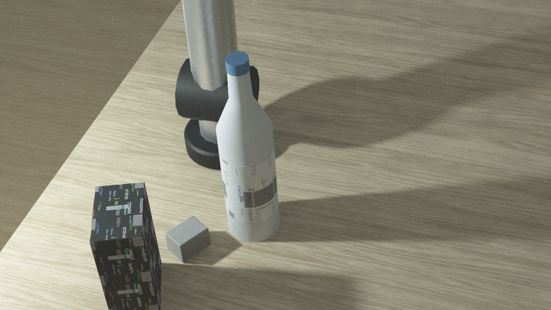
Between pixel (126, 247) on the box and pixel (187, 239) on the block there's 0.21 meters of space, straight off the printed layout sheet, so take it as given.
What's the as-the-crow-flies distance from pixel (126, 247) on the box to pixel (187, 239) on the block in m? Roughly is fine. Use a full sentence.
Measured in 3D, the distance from pixel (126, 247) on the box to pixel (187, 239) on the block is 0.21 meters.
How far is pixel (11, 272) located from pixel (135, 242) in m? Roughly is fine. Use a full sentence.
The Euclidean distance from pixel (11, 272) to pixel (135, 242) measures 0.35 meters.
